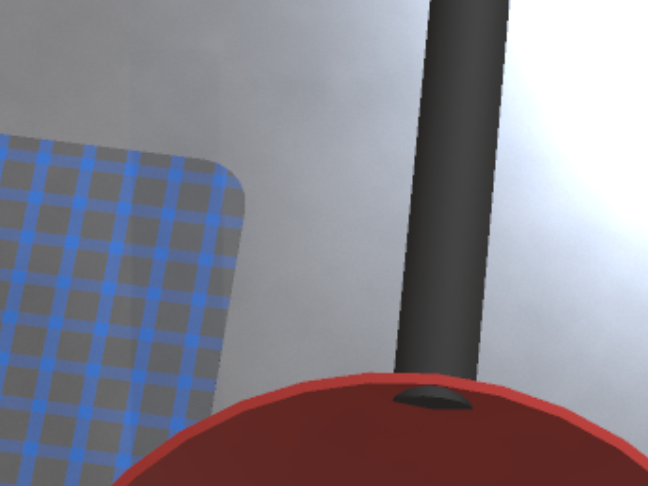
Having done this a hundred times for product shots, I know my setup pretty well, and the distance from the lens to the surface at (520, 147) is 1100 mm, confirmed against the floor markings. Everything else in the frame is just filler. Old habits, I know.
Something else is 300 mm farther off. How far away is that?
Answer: 1400 mm
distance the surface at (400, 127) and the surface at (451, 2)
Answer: 175 mm
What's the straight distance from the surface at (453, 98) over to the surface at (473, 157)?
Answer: 22 mm
